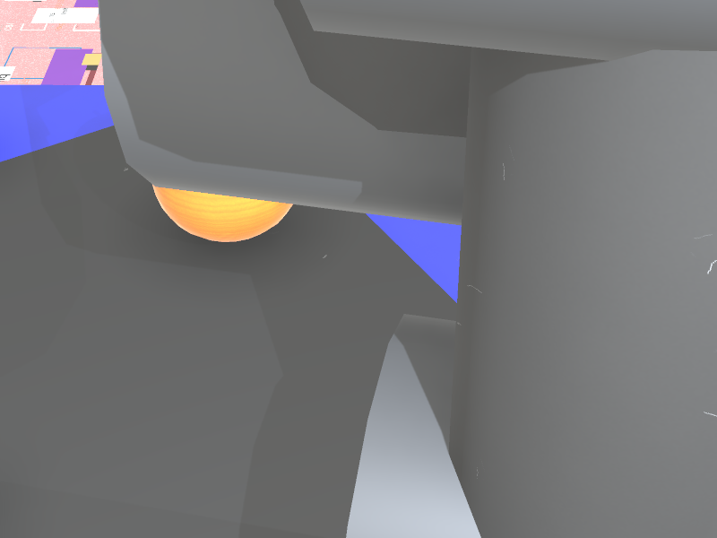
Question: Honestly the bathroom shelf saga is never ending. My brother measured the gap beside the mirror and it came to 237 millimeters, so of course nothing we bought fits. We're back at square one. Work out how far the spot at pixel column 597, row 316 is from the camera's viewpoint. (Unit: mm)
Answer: ~181 millimeters.

